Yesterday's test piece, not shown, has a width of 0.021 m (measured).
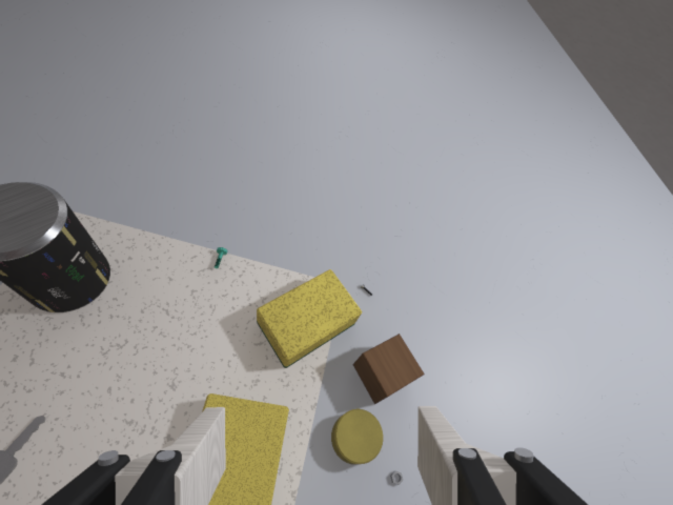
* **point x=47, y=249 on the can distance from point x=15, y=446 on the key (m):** 0.162
